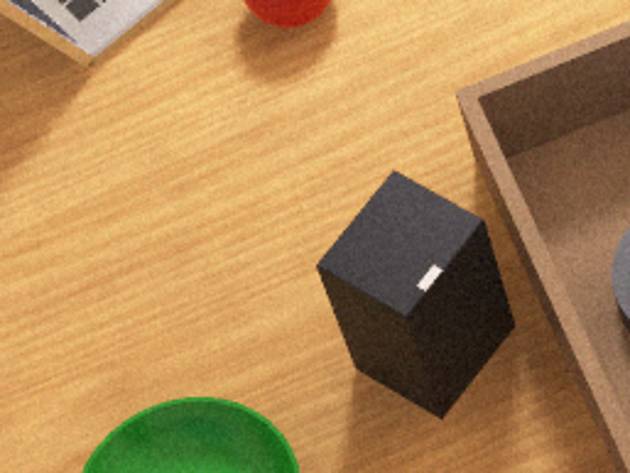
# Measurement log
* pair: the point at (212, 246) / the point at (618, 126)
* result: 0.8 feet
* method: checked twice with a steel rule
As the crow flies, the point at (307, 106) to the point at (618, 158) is 0.6 feet.
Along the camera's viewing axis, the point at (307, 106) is 6.8 feet out.
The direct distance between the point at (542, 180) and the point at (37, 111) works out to 1 foot.
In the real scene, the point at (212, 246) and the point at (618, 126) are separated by 0.8 feet, point to point.
